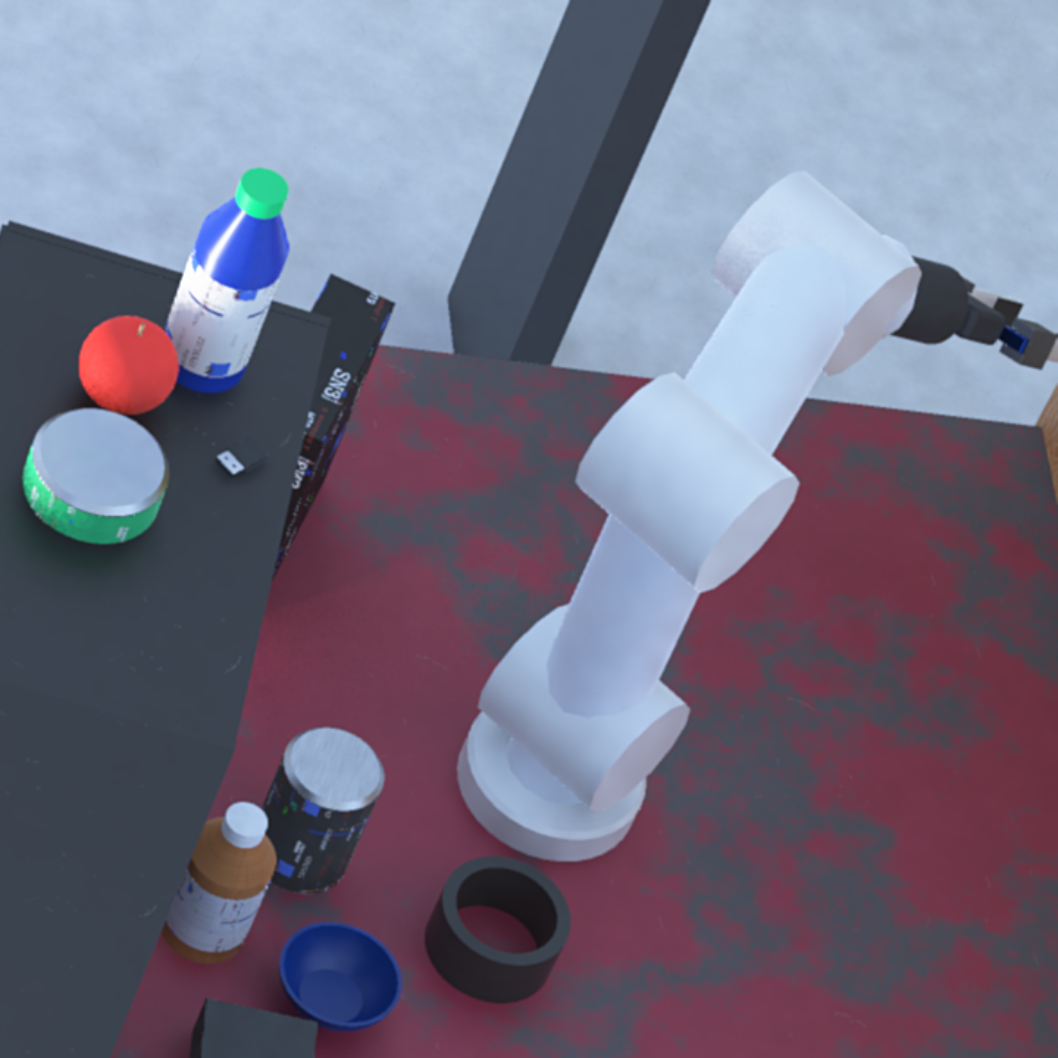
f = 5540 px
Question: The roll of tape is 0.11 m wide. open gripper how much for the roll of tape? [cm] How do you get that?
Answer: Actual size = 11.0 cm (from the question)
There's nothing to calculate: the width is 11.0 cm.
